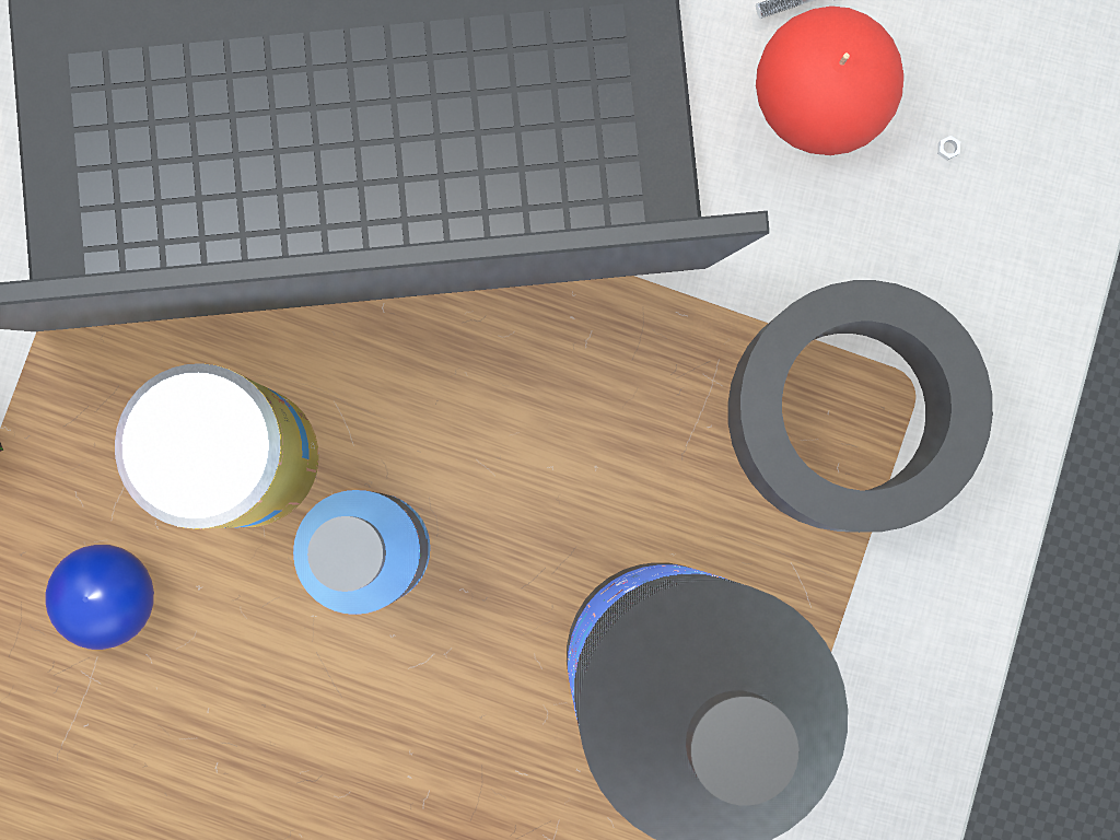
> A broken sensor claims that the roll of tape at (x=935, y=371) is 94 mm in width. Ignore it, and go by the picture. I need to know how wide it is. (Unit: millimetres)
118
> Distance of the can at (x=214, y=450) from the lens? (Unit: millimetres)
638
